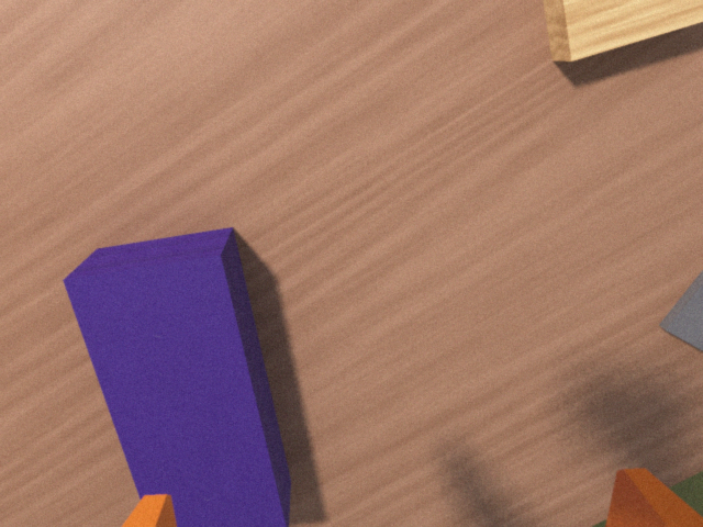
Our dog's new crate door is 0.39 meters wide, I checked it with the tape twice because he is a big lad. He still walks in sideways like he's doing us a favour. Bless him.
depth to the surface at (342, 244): 0.253 meters.
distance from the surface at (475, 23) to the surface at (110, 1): 0.139 meters.
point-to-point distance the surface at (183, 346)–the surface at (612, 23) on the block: 0.203 meters.
